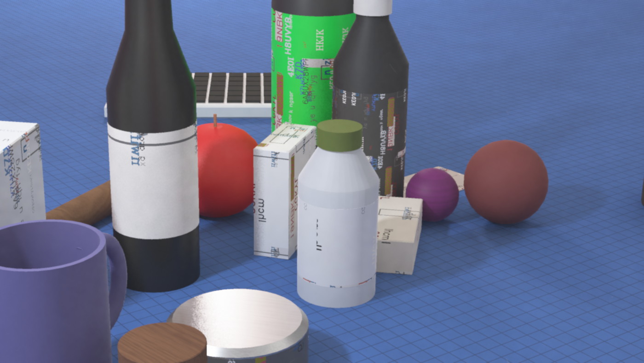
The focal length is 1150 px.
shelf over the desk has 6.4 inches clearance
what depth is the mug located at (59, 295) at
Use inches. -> 23.8 inches
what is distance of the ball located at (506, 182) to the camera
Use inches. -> 34.8 inches
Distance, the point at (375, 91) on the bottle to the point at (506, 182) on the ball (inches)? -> 4.8 inches
